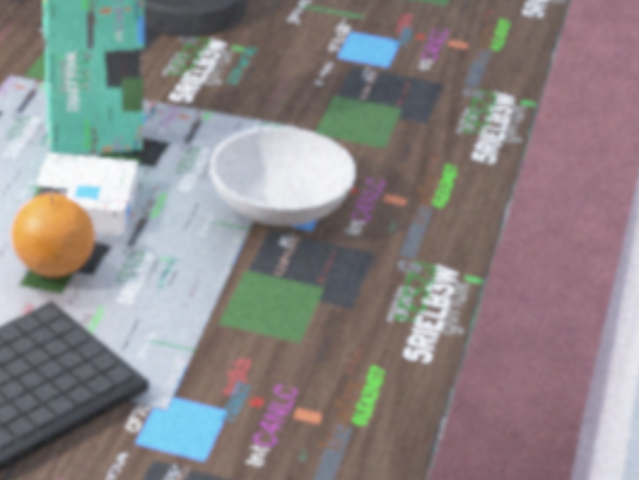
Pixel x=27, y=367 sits 124.2 cm from the camera.
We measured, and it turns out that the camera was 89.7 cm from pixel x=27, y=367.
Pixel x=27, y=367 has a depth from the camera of 89.7 cm.
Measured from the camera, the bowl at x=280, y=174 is 108.6 cm away.
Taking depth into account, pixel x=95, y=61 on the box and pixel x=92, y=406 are 27.8 cm apart.
